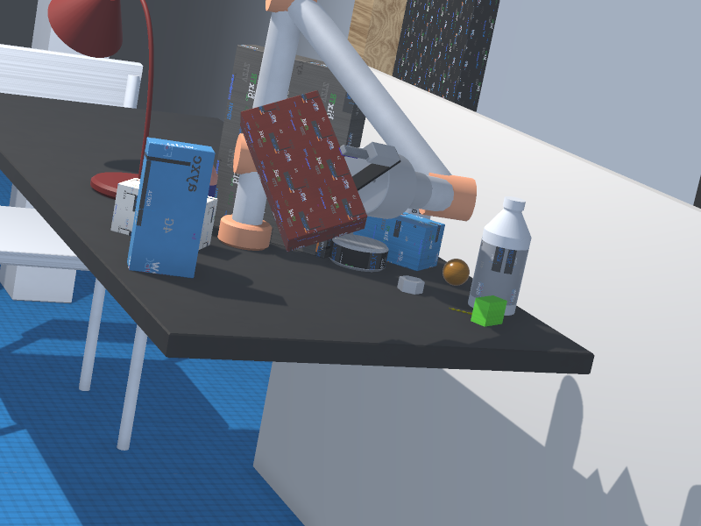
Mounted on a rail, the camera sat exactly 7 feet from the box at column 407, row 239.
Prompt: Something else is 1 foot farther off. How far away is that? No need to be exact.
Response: 8 feet

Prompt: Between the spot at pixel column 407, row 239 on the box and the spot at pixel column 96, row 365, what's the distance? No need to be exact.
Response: 6 feet

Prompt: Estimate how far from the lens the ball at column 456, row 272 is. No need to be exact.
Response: 7 feet

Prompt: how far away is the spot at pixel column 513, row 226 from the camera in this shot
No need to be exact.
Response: 6 feet

